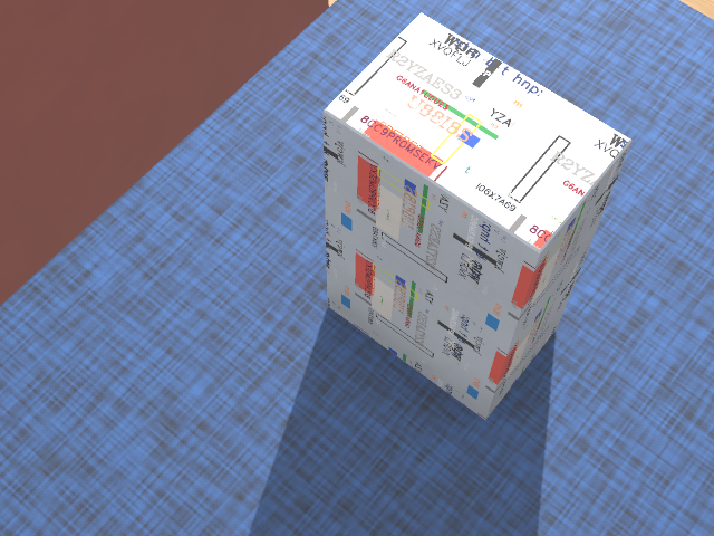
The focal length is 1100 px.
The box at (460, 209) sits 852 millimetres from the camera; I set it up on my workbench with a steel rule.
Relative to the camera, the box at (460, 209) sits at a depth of 852 millimetres.
